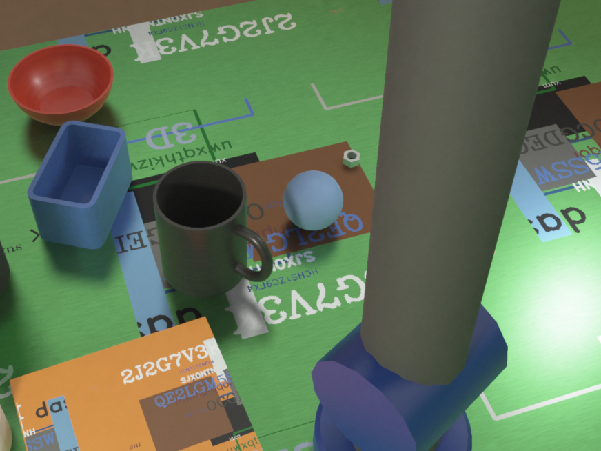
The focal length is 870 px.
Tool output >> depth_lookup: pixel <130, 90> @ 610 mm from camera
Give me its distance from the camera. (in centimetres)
61 centimeters
